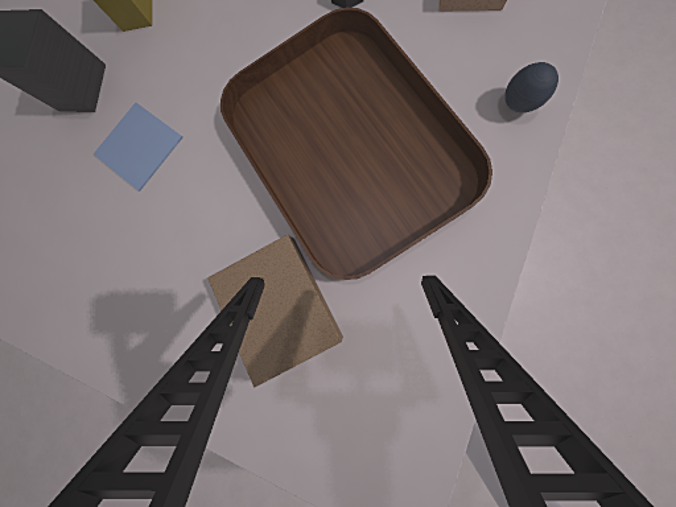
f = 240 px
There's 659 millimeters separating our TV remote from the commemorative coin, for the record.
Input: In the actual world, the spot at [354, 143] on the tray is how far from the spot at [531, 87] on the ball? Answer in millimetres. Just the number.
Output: 164
